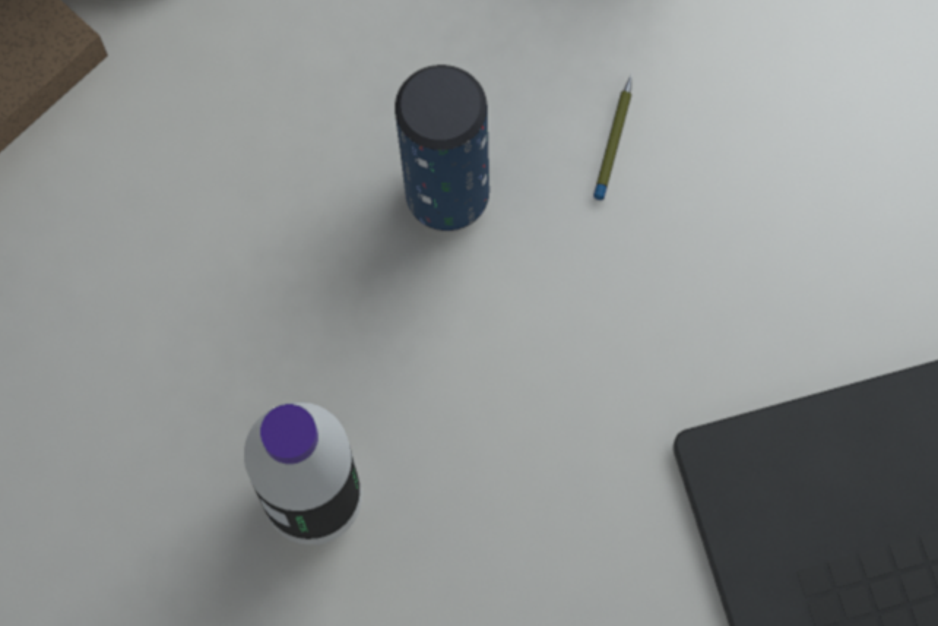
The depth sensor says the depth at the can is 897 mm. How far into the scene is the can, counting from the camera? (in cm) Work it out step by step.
Depth = 89.7 cm (your figure)
Answer: 89.7 cm
